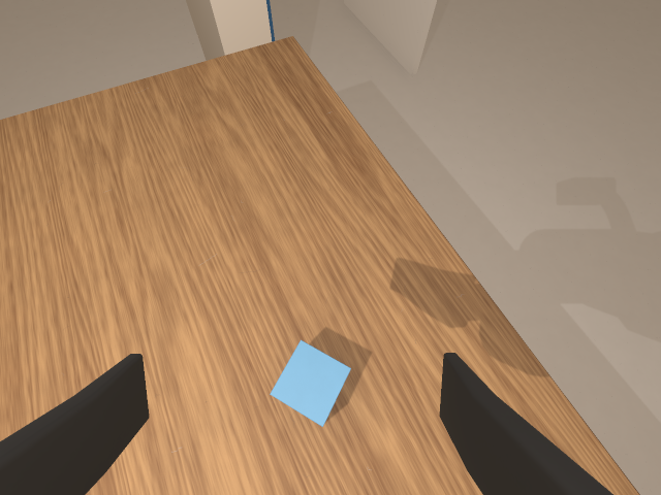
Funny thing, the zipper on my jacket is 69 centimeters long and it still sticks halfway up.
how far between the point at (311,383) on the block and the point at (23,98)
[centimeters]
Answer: Around 235.1 cm, point to point.
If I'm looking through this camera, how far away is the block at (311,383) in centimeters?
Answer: Roughly 27.9 cm from the viewpoint.
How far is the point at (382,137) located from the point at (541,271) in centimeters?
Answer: About 94.4 cm, straight-line.
